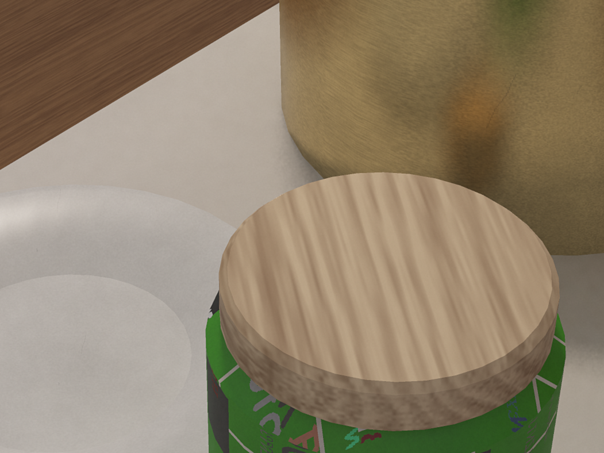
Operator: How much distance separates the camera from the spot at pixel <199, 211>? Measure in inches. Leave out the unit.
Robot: 22.6
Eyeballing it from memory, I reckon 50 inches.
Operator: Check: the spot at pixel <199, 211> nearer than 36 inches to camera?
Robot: yes
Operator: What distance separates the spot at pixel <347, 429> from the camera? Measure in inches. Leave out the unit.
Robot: 14.6
